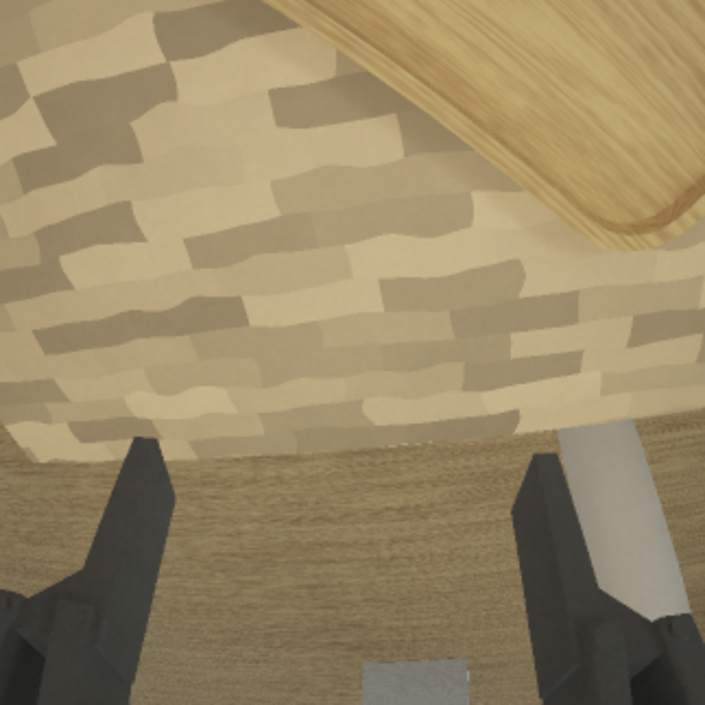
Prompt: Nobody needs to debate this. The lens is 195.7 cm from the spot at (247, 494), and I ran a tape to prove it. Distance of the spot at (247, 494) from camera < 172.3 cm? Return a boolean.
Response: false

